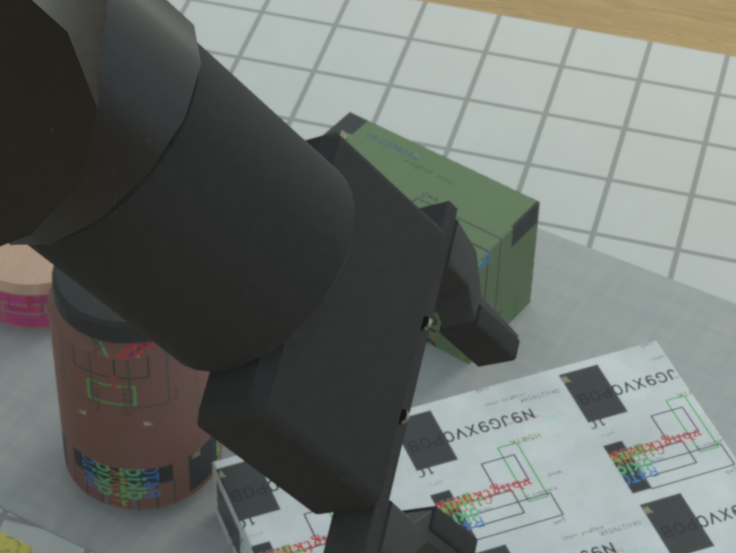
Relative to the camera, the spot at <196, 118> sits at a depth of 0.59 m.
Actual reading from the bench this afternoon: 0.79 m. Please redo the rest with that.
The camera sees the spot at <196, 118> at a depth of 0.79 m.
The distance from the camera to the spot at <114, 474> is 1.54 m.
